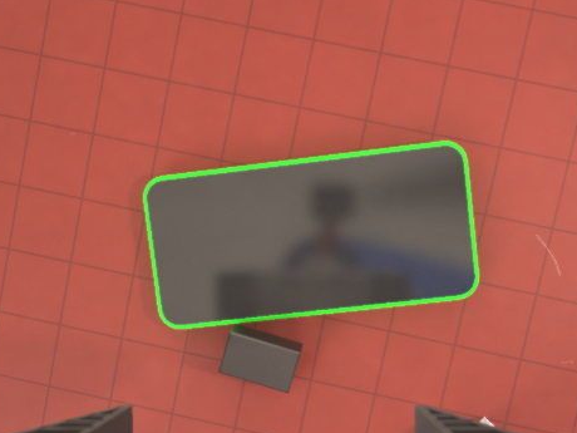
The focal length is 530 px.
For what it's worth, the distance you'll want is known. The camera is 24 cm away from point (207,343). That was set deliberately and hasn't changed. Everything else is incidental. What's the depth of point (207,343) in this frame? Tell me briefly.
That's 24 cm.
